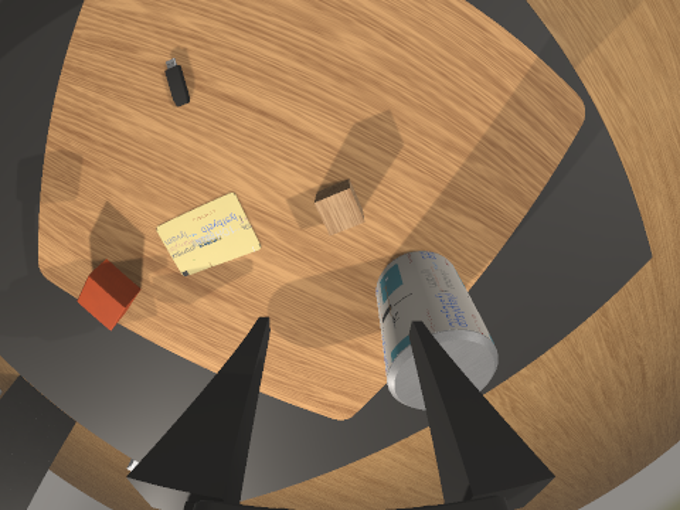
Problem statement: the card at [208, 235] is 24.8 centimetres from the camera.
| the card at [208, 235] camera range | 24.8 centimetres |
